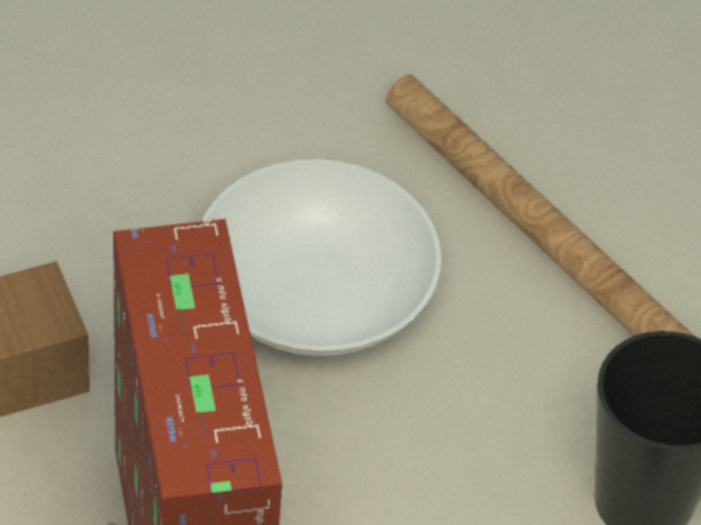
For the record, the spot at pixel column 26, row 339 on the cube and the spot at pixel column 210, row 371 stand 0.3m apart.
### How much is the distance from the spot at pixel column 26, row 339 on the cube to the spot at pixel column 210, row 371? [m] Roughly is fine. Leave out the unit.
0.3

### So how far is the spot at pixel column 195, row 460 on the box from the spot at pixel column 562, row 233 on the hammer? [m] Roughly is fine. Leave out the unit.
0.6

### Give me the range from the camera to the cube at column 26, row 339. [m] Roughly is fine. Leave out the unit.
2.2

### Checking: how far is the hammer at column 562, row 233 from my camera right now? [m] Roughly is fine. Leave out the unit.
2.4

